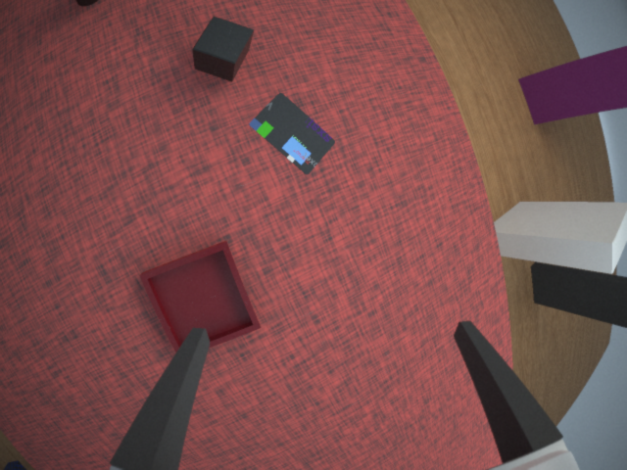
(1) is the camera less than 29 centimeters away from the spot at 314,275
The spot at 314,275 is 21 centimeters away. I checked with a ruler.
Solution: yes
